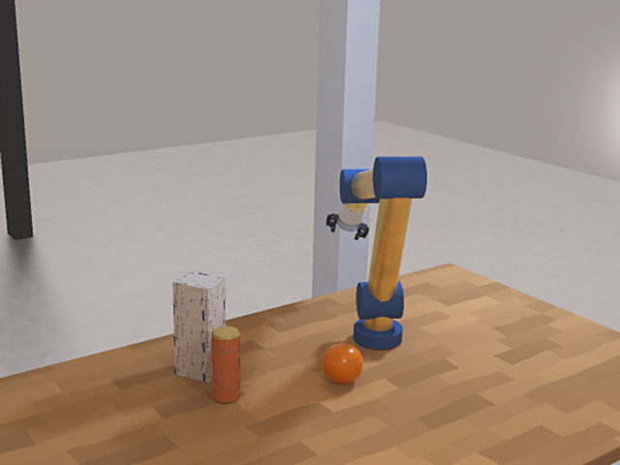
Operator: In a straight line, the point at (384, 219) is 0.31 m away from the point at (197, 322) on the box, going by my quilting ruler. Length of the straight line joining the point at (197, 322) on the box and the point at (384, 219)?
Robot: 0.31 m
